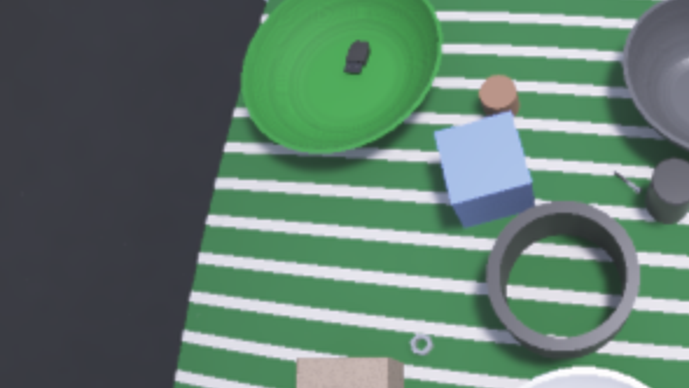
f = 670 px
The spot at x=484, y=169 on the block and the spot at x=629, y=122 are 12.2 centimeters apart.
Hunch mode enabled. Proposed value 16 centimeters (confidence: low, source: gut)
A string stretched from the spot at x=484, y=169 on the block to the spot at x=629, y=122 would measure 12.2 centimeters.
